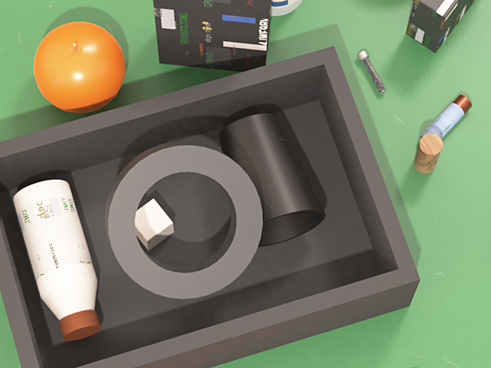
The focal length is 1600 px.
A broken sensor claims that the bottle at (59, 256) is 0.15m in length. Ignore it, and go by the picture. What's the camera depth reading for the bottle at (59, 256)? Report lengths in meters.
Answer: approximately 1.22m
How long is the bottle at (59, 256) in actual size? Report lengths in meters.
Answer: approximately 0.13m
